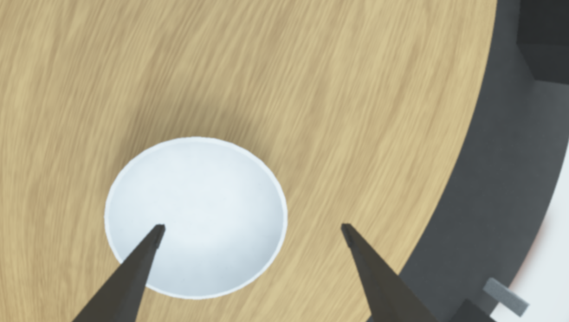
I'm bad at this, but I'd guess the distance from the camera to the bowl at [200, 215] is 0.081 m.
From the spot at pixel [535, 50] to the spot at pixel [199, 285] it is 2.39 m.
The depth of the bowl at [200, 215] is 0.219 m.
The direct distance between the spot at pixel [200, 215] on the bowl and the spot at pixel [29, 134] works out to 0.165 m.
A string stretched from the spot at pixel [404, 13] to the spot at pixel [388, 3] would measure 0.022 m.
